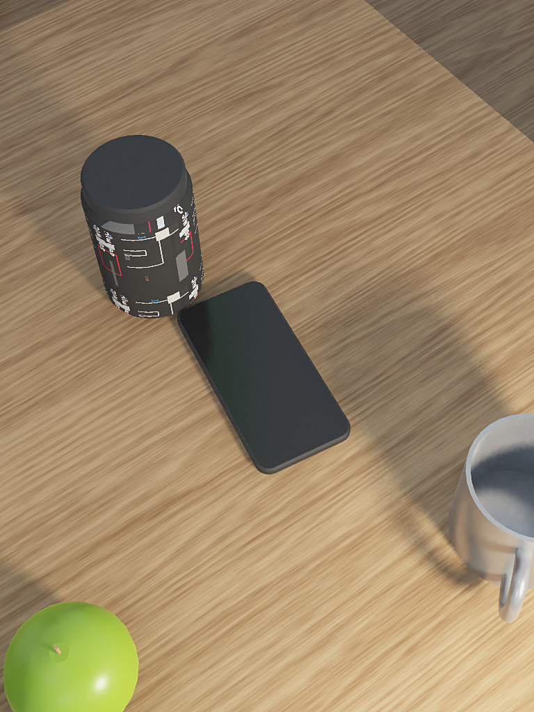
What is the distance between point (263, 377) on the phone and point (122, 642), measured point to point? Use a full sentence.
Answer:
Point (263, 377) on the phone and point (122, 642) are 0.231 meters apart.
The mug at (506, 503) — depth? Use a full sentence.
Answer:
The scene depth at the mug at (506, 503) is 0.68 meters.
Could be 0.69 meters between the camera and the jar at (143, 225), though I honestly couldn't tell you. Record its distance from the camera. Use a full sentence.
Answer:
The z-distance from the camera to the jar at (143, 225) is 0.679 meters.
